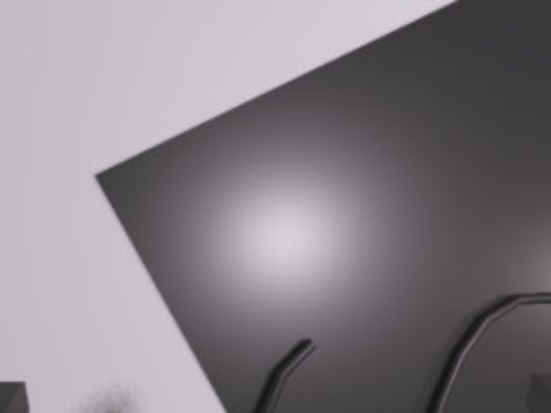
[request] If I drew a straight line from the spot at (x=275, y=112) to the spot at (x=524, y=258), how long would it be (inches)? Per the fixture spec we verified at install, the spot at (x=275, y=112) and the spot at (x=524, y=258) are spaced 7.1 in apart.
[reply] 7.1 in.
